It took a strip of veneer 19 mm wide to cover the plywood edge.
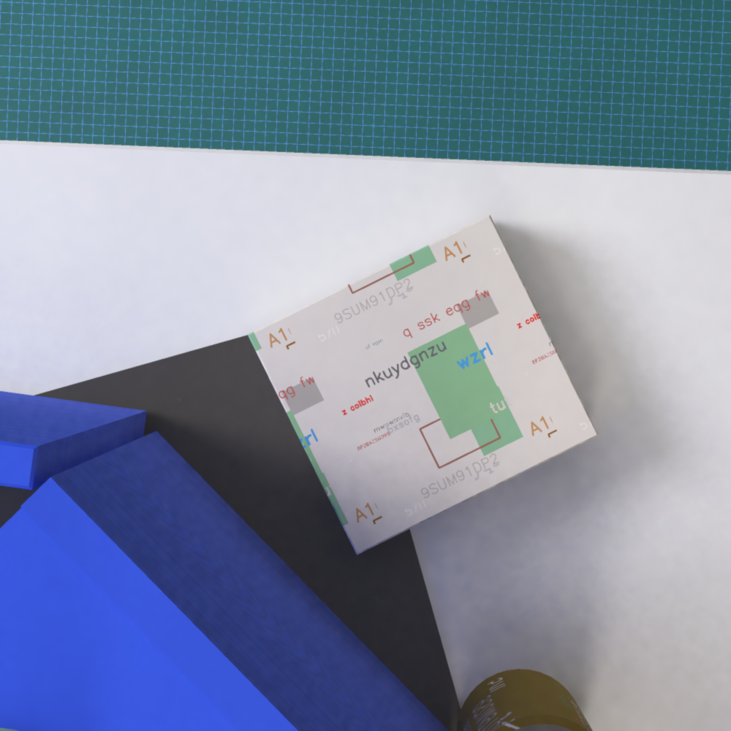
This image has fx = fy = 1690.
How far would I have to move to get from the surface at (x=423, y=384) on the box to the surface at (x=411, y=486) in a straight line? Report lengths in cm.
Between the surface at (x=423, y=384) on the box and the surface at (x=411, y=486), the distance is 4.7 centimeters.

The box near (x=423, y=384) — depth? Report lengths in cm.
Relative to the camera, the box near (x=423, y=384) sits at a depth of 77.8 centimeters.

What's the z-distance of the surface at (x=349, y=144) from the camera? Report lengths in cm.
Relative to the camera, the surface at (x=349, y=144) sits at a depth of 164.9 centimeters.

